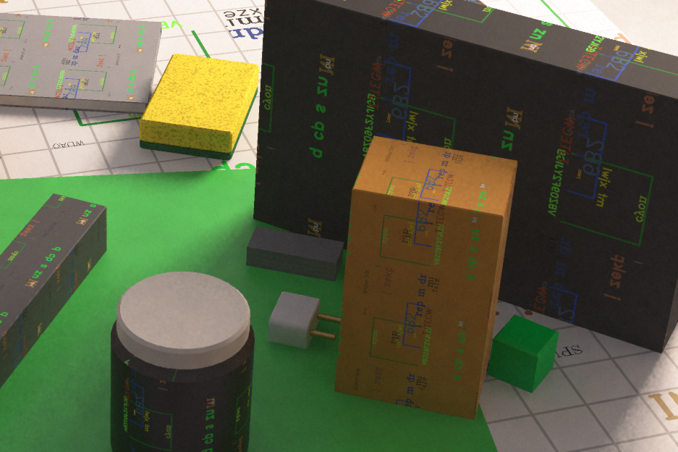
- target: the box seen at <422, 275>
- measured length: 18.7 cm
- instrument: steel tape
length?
18.7 cm
